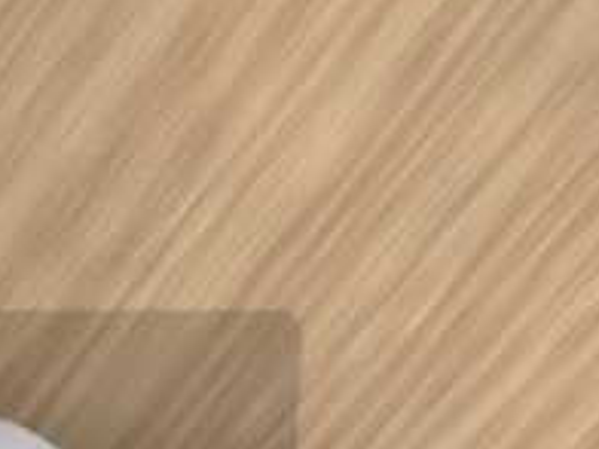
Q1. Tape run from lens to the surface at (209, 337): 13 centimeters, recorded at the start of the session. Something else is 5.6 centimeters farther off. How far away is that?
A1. 18.6 centimeters.

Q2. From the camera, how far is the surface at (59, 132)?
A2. 12.5 centimeters.

